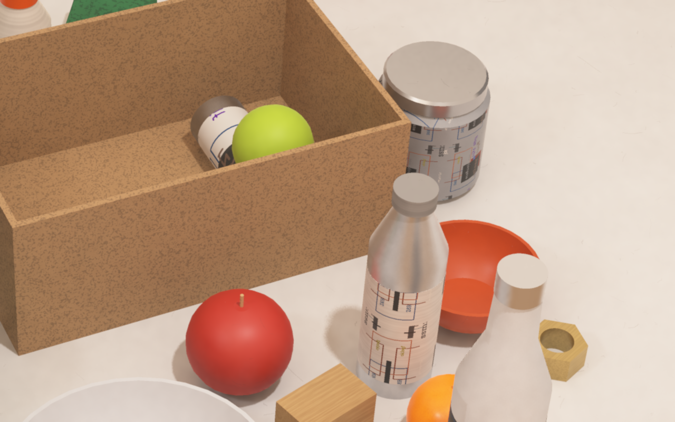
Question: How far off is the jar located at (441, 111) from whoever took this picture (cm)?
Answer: 154 cm

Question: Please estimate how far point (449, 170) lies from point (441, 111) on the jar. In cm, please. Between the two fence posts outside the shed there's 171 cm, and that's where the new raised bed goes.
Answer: 6 cm

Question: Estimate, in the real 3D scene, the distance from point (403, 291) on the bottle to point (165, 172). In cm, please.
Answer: 30 cm

